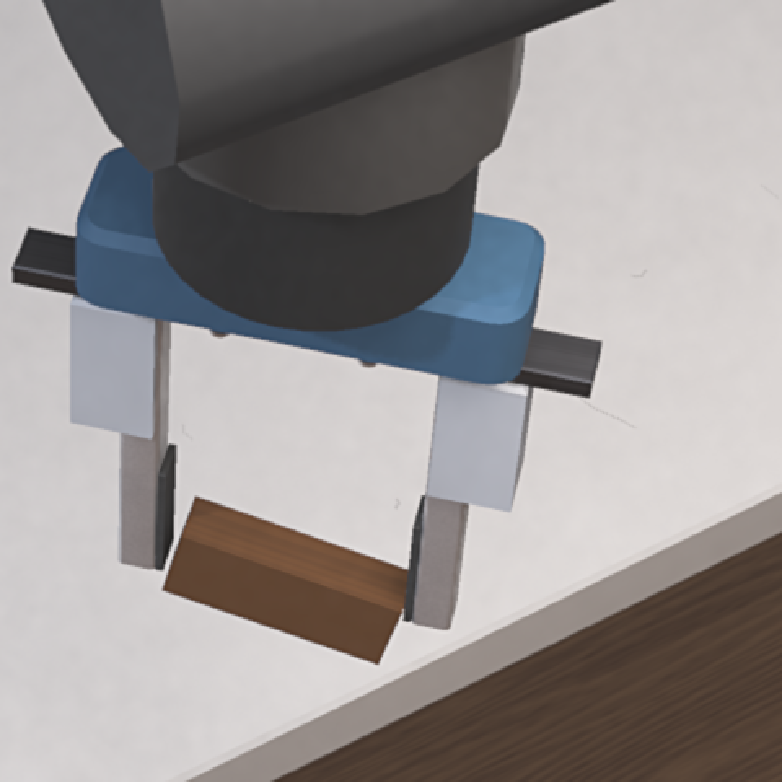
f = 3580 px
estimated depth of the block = 87 cm
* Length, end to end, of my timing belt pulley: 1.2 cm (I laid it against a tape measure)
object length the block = 6 cm
